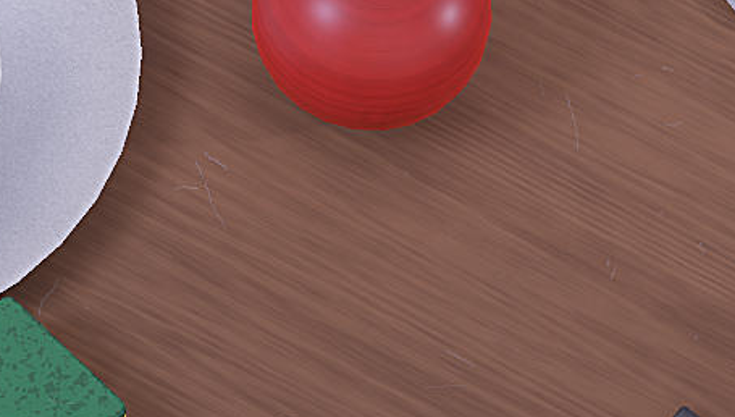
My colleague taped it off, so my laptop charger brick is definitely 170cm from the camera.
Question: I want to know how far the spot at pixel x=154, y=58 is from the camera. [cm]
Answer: About 93.9cm.

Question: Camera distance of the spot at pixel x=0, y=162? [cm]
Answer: About 90.7cm.

